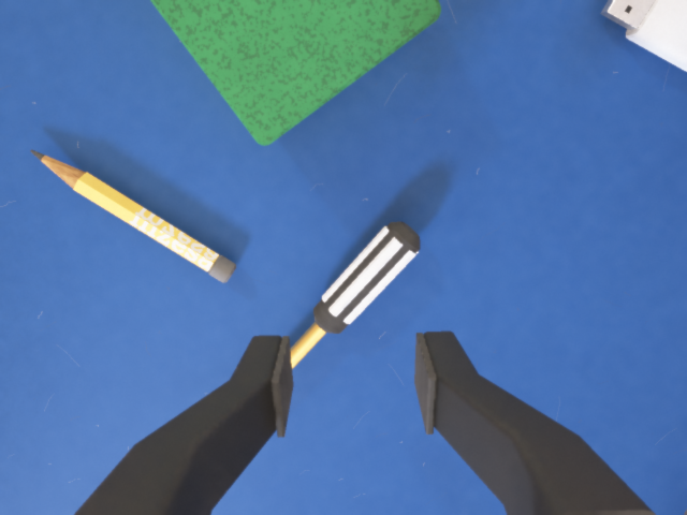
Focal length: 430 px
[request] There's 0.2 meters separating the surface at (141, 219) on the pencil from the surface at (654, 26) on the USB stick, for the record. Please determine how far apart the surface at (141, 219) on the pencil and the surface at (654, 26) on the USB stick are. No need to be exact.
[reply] 0.2 meters
